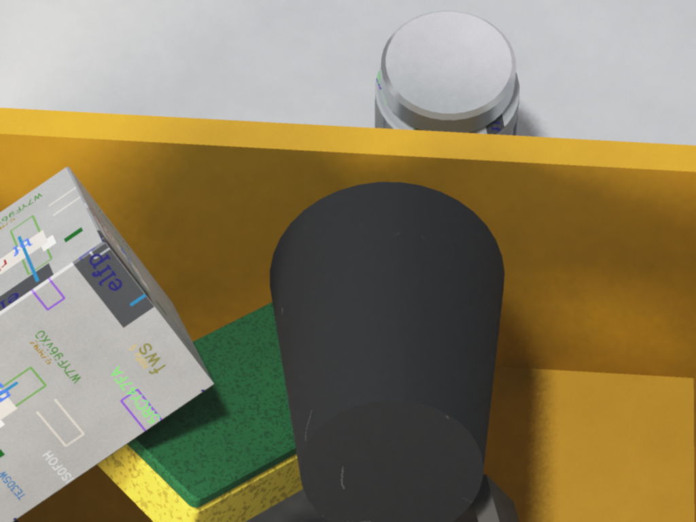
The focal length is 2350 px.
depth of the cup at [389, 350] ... 816 millimeters
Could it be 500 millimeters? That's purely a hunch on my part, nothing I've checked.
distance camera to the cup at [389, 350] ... 816 millimeters
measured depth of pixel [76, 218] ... 845 millimeters
